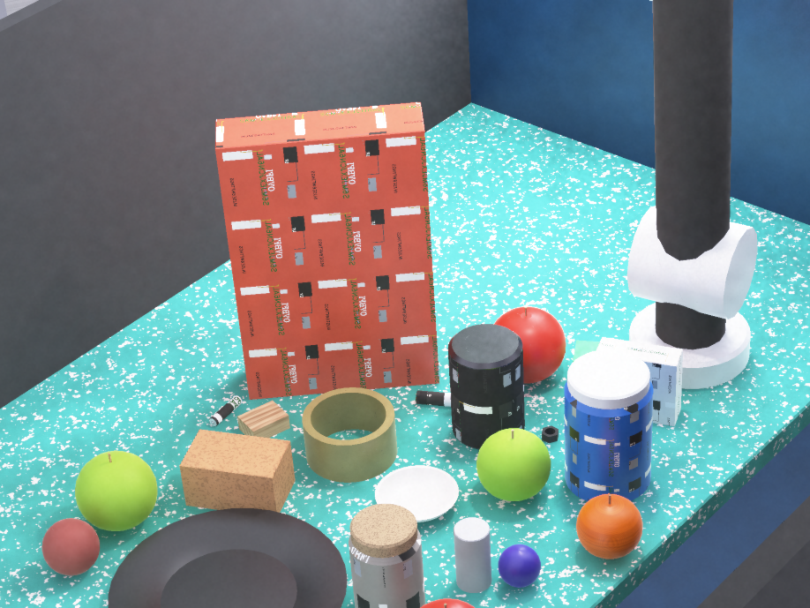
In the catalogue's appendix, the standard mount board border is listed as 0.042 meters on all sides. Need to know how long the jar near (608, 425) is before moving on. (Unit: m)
0.14
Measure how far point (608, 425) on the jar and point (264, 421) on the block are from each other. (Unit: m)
0.38
